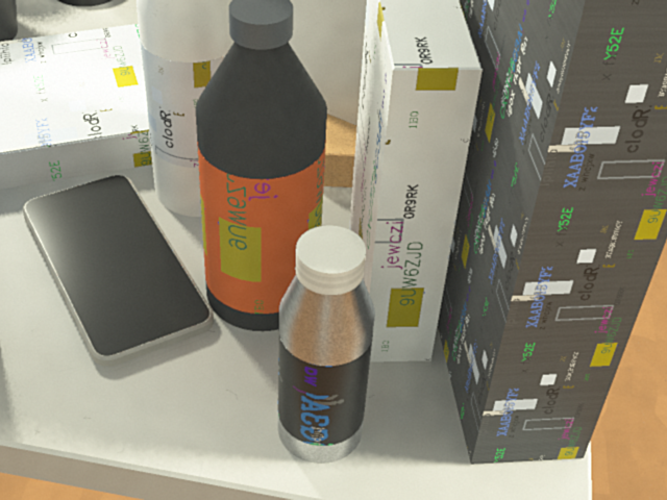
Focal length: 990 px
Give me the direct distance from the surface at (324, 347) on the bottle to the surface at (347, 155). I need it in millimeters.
226 mm
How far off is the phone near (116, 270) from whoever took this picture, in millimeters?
578 mm
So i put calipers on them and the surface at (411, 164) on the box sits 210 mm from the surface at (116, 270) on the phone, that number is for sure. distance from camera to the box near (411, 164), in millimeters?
446 mm
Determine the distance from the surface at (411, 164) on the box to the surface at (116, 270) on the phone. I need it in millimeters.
210 mm
